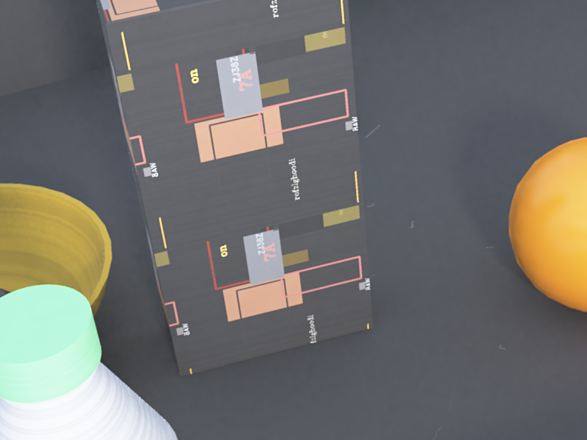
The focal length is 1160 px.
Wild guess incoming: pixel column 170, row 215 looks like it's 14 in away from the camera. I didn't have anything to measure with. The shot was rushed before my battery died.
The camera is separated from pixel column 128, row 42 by 17 in.
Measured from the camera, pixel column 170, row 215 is 19 in away.
